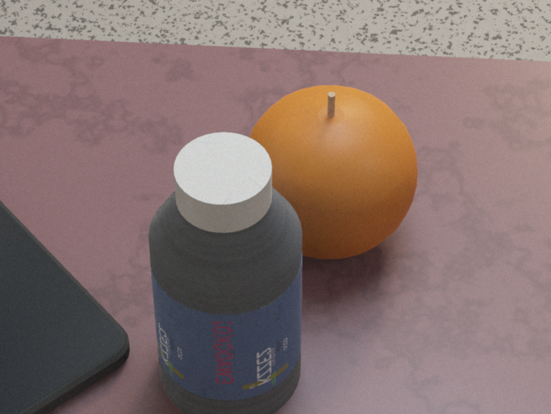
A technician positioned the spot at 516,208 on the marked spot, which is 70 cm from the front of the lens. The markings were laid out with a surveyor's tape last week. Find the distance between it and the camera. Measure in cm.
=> 70 cm
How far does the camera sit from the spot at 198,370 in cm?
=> 61.5 cm
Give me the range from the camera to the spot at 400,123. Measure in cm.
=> 66.5 cm
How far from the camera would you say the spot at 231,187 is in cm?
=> 56.9 cm
